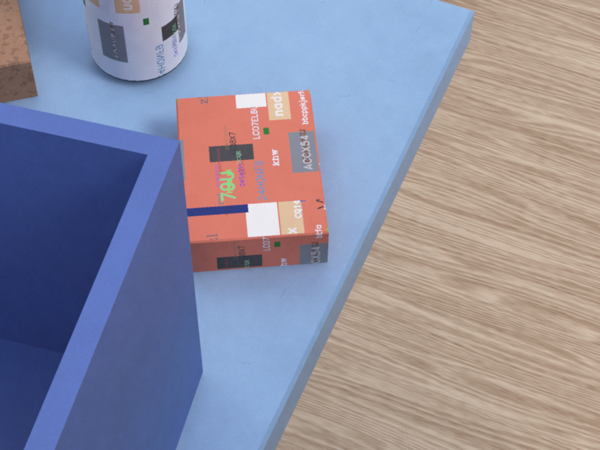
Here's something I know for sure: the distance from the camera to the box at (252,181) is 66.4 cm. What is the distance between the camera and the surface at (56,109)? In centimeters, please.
72.4
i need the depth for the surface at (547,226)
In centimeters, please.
161.3
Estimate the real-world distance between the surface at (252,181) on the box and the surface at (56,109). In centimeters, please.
12.9
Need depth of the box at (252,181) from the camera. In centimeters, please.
66.4
